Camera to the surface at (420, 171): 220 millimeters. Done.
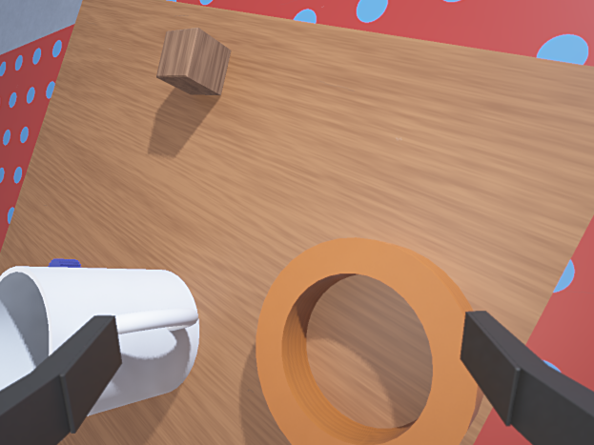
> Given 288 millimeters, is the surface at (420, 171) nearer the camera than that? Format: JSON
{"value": true}
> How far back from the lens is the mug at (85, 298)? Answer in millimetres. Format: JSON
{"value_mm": 237}
